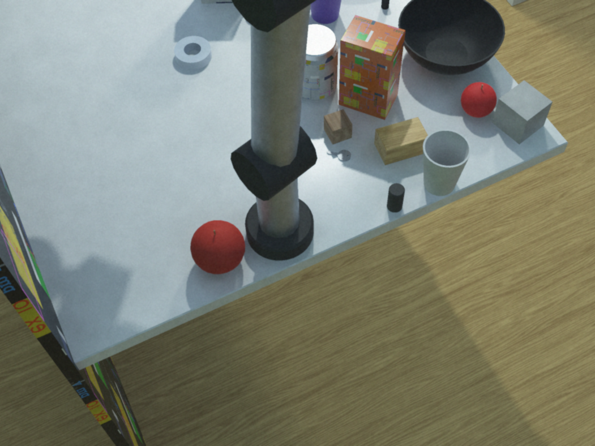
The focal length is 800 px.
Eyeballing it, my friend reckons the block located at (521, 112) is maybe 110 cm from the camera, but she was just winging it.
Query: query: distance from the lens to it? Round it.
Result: 133 cm
